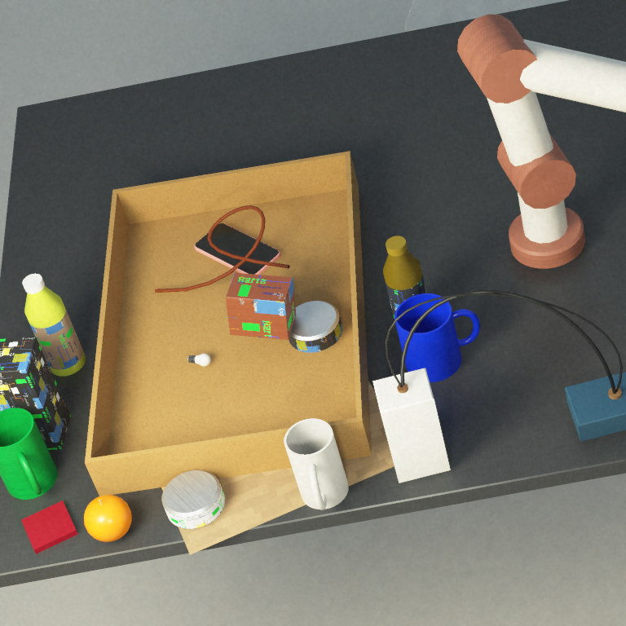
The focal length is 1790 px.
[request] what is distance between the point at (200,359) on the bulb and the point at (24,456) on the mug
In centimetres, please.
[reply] 32 centimetres.
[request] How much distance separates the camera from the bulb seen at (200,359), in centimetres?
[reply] 273 centimetres.
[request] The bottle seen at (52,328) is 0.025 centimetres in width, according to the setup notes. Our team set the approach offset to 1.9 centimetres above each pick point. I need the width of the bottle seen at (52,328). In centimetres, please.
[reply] It looks closer to 6 centimetres, so I'd double-check that 0.025 centimetres.
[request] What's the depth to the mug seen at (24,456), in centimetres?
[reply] 254 centimetres.
